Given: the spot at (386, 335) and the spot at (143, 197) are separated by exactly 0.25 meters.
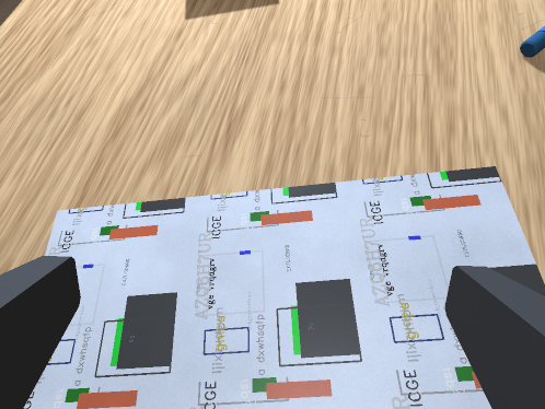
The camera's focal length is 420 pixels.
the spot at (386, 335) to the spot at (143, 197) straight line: 0.25 meters
